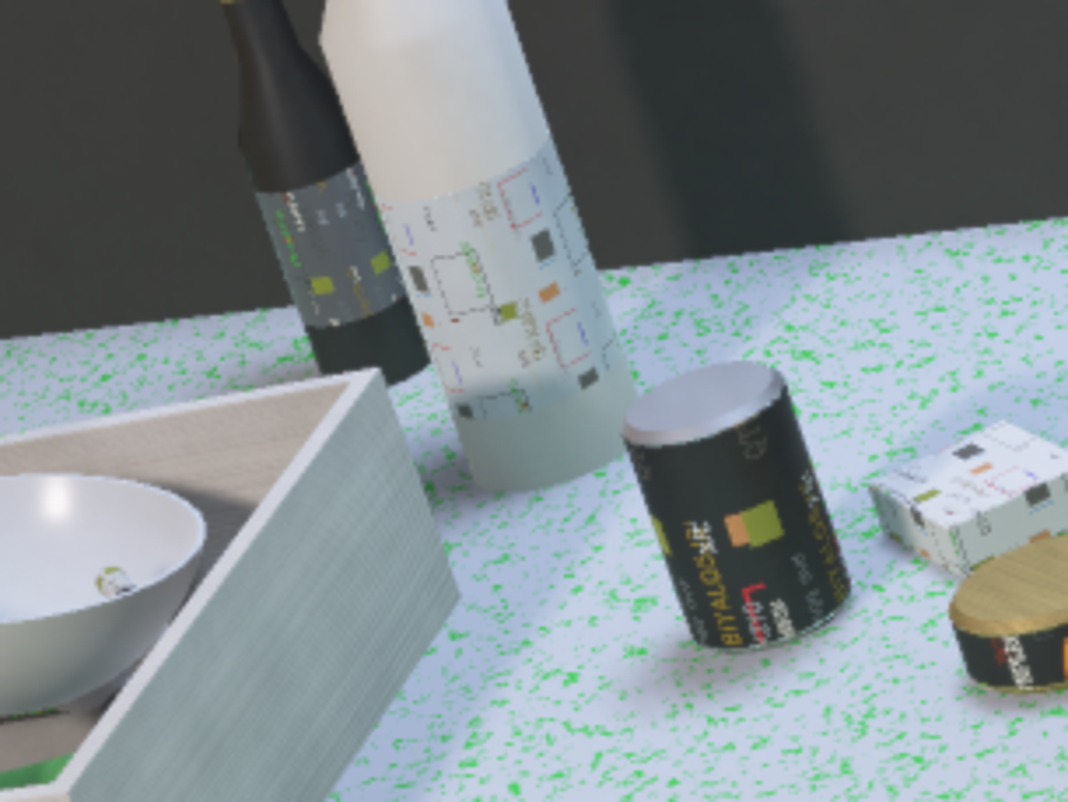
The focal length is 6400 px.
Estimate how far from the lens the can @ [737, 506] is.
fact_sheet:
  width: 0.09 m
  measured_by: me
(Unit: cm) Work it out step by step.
Actual size ≈ 9.0 cm (your figure)
Endpoints: (655, 534), (818, 480)
Size in the image = √((818 - 655)² + (534 - 480)²) = 172 px
Depth = focal length · actual size / size in the image = 6400 · 9.0 / 172 = 334.9 cm
